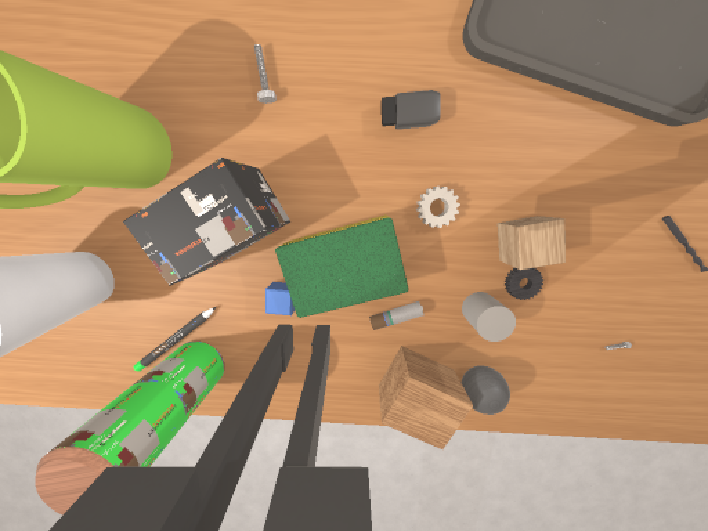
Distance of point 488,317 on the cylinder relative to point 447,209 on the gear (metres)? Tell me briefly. Around 0.098 meters.
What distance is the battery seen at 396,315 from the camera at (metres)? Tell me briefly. 0.26 meters from the camera.
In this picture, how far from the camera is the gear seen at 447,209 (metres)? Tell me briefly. Around 0.24 meters.
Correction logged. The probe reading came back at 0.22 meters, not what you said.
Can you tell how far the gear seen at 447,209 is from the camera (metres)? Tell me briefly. 0.22 meters.
